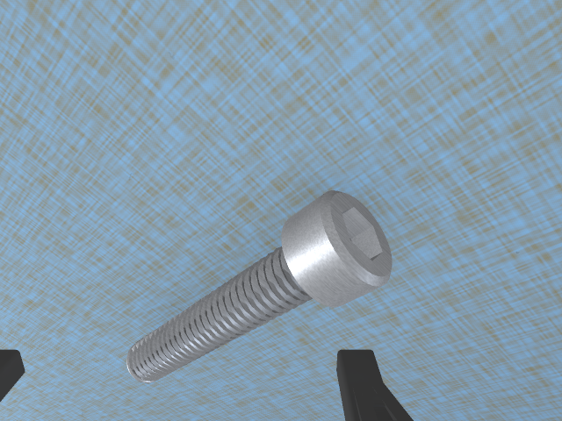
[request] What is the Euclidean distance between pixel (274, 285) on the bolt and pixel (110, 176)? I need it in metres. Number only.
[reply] 0.07
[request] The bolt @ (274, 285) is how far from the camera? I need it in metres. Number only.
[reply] 0.123
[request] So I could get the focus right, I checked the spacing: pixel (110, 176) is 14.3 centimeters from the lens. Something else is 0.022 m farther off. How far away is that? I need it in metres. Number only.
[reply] 0.165
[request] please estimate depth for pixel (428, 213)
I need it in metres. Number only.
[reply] 0.125
